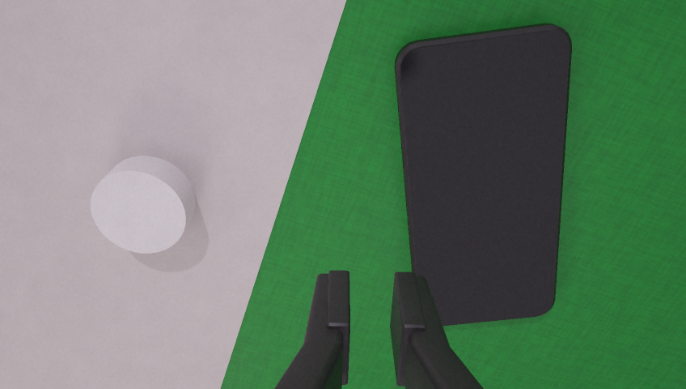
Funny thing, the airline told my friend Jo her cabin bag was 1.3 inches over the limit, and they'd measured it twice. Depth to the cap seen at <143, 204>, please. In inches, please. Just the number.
9
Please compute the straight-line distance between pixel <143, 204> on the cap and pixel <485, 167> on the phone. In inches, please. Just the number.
6
